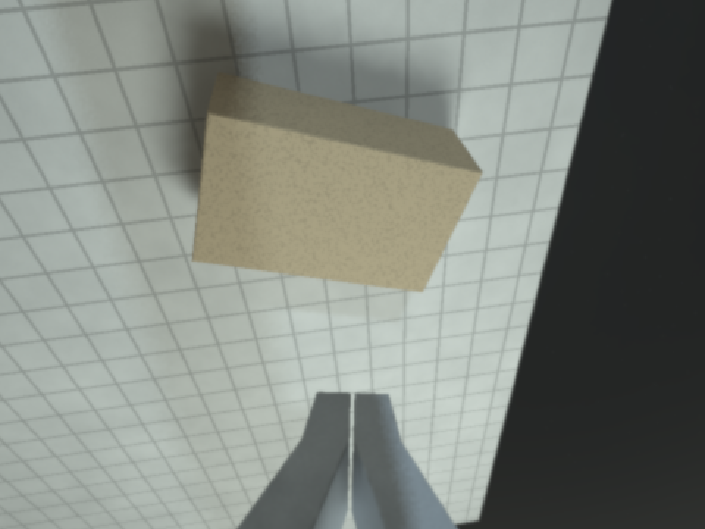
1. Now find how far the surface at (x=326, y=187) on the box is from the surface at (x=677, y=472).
about 2637 mm
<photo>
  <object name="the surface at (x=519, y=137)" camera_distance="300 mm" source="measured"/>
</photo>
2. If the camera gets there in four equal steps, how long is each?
75 mm
